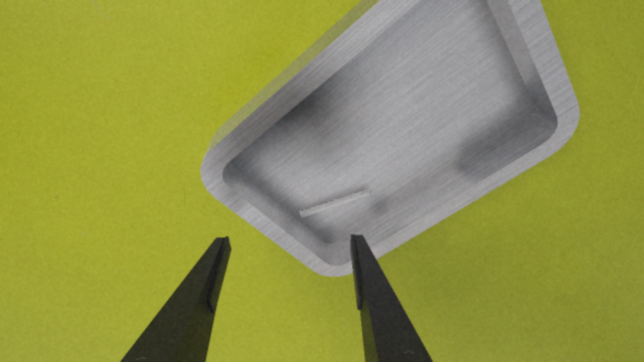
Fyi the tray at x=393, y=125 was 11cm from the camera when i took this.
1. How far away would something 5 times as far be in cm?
55
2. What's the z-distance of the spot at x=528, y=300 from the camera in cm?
17.7
